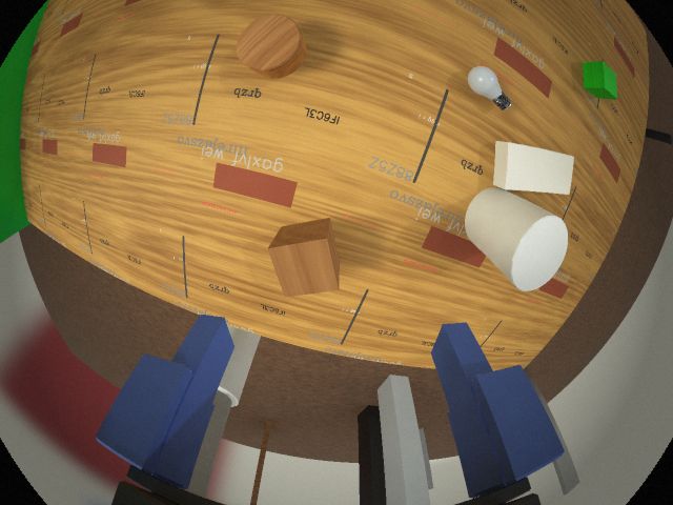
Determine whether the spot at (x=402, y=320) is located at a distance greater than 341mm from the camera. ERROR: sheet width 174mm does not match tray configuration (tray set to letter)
No.
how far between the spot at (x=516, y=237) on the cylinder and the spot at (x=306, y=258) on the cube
I'd say 151mm.
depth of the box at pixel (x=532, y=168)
Estimated at 155mm.
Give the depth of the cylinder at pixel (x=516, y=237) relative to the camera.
Estimated at 129mm.
